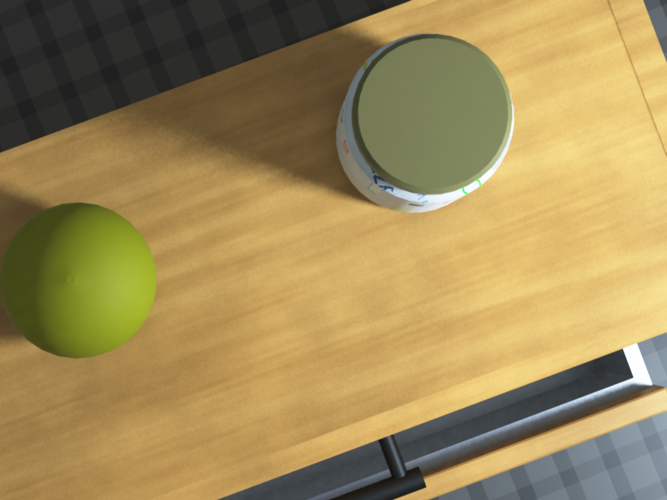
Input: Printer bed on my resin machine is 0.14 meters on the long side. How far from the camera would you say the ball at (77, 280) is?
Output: 0.81 meters
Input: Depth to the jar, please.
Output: 0.76 meters
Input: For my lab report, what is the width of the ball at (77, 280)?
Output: 0.07 meters
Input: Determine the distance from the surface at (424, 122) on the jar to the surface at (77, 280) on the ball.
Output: 0.16 meters
